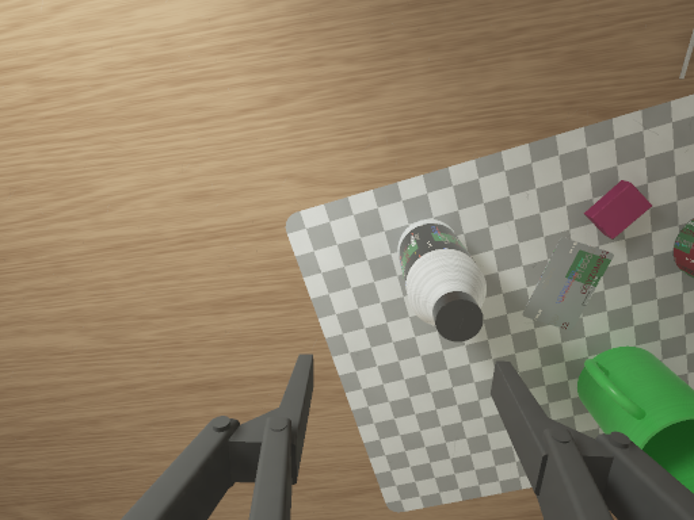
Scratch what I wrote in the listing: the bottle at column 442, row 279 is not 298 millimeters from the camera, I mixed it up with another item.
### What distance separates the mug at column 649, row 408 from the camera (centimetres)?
Roughly 36.3 cm

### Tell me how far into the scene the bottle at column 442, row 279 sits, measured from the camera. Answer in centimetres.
Roughly 29.3 cm

